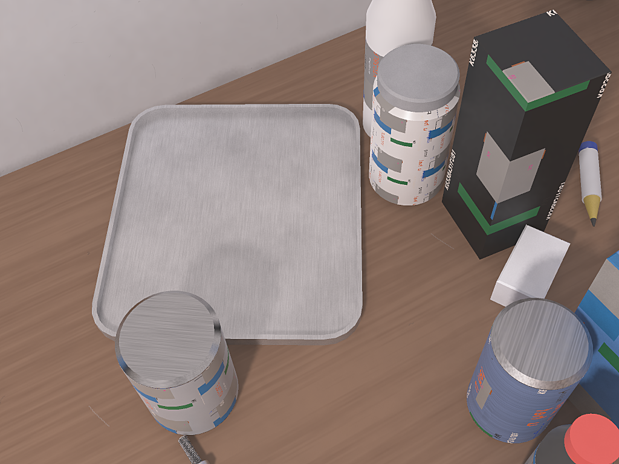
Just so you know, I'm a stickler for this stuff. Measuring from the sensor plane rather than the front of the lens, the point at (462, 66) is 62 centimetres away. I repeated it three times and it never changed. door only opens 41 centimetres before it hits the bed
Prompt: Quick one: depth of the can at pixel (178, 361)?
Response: That's 38.9 centimetres.

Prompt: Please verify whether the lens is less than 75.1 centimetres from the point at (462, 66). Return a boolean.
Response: true

